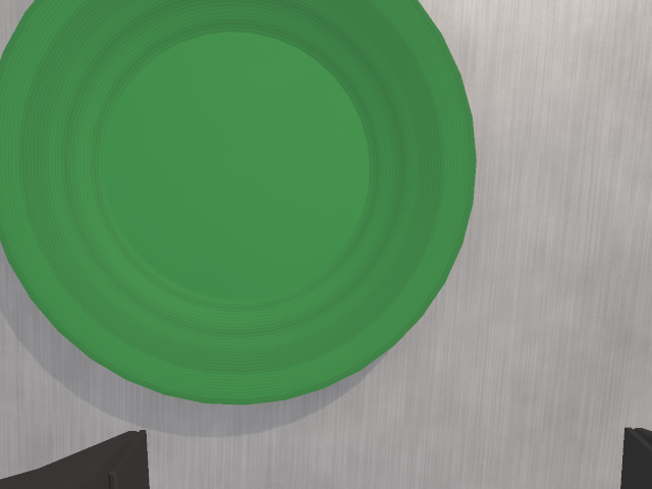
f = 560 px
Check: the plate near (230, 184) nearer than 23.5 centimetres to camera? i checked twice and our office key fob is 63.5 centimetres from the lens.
no
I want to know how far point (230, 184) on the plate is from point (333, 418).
around 13.7 centimetres
